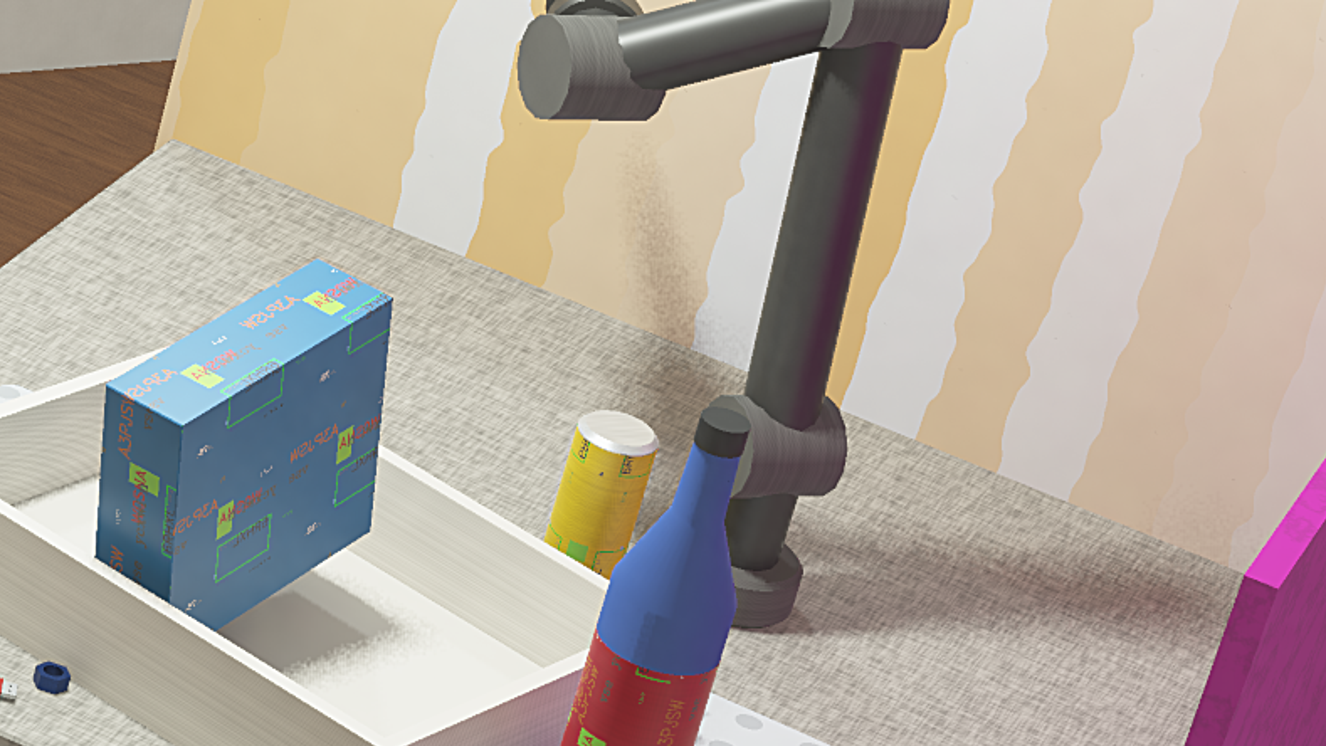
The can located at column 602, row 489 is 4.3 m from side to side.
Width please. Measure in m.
That 4.3 m doesn't fit this picture. I'd estimate 0.05 m.

